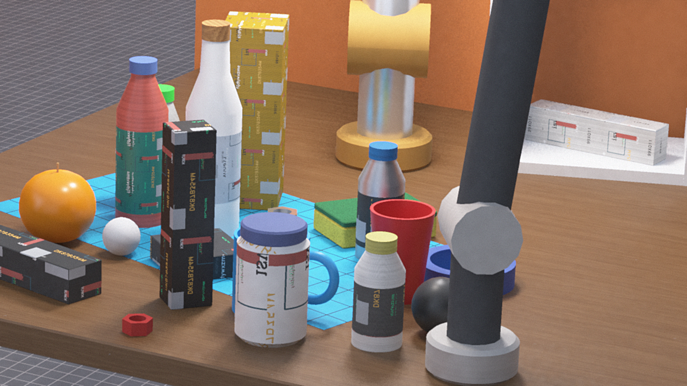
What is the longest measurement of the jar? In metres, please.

approx. 0.13 metres

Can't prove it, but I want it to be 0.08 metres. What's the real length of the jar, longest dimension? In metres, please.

approx. 0.13 metres

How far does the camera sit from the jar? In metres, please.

approx. 2.29 metres

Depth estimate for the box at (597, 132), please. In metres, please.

approx. 2.93 metres

